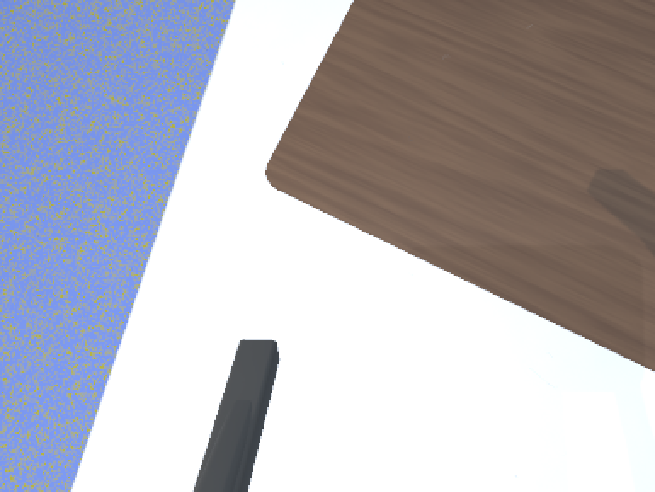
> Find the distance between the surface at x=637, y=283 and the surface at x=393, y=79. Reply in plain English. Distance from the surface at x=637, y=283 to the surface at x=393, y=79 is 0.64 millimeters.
About 158 millimeters, going by the photo. Is 0.64 millimeters a typo?
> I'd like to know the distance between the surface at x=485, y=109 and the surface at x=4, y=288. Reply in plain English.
I get 1059 millimeters.
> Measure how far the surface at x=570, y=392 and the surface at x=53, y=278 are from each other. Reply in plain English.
Straight line: 1033 millimeters.
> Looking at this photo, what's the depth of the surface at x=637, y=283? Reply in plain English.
About 309 millimeters.
